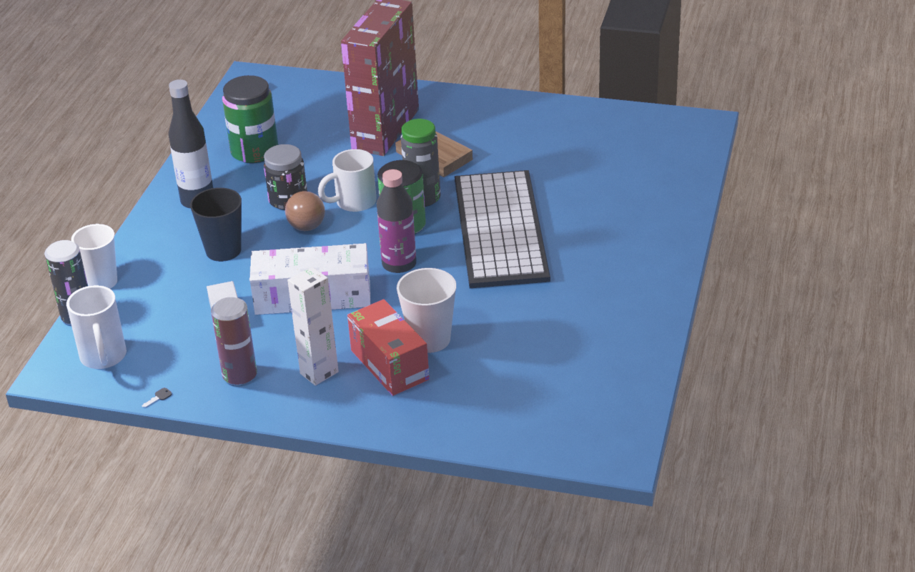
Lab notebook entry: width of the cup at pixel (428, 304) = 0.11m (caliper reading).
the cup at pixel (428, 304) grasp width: 0.11m.
